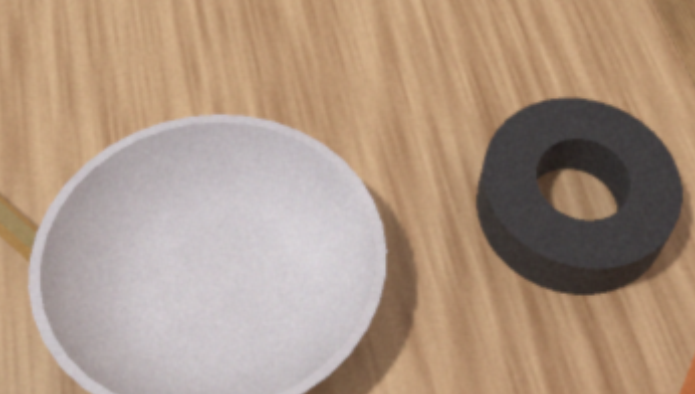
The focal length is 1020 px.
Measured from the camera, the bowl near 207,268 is 0.33m away.
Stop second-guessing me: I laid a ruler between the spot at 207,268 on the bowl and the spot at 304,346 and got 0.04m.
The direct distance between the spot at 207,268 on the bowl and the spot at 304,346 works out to 0.04m.
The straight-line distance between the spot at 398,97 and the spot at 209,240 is 0.08m.
